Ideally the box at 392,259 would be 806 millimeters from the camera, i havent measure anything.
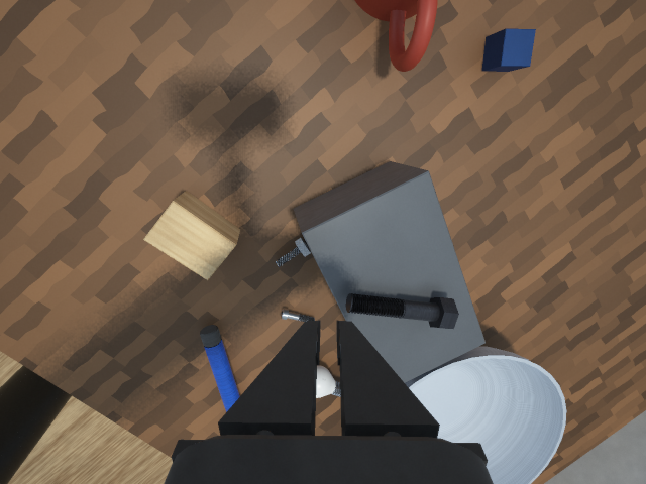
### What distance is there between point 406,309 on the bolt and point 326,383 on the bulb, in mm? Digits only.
122

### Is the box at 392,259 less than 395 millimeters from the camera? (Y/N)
Y

